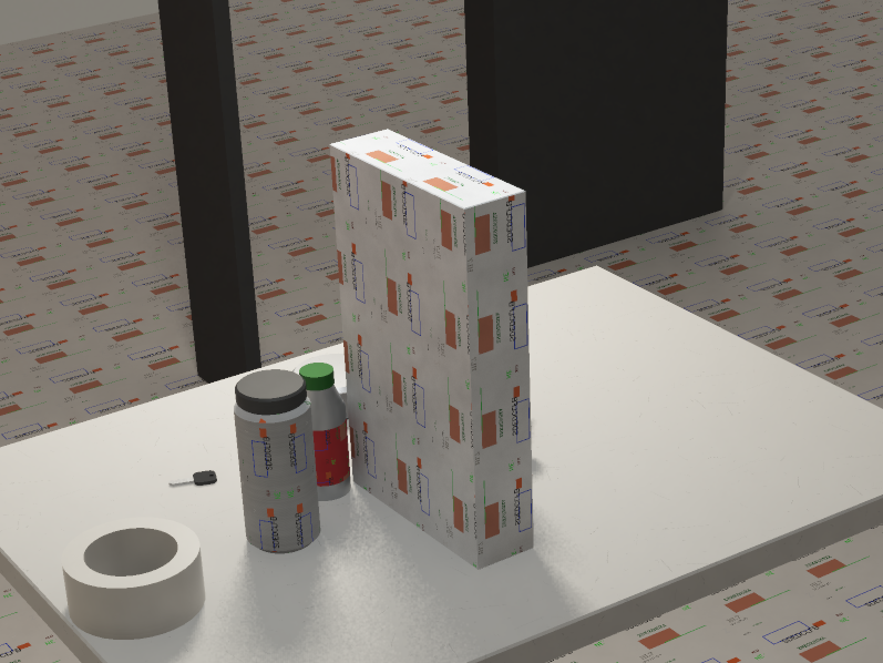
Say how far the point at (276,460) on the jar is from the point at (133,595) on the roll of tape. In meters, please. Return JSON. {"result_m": 0.17}
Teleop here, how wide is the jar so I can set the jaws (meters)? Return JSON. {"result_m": 0.06}
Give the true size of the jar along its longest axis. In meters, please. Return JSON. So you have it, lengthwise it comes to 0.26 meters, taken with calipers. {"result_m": 0.26}
